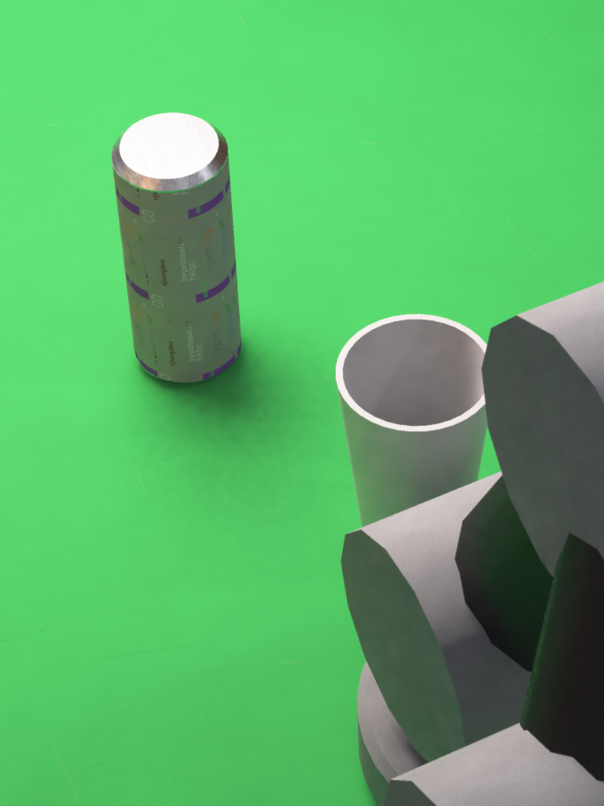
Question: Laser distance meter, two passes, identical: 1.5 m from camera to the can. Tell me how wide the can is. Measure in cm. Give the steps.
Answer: Distance from the camera = 150.0 cm (from the question)
Opposite edges: (122, 252), (233, 243)
Apparent size = sqrt((233 - 122)^2 + (252 - 243)^2) = 111 px
Focal length: about 2410 px
Physical size = distance from the camera * apparent size / focal length = 150.0 * 111 / 2410 = 6.9 cm
